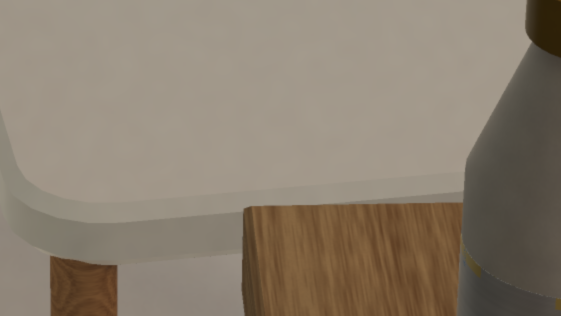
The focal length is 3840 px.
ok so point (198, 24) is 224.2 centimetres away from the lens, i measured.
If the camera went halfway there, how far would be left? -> 112.1 centimetres
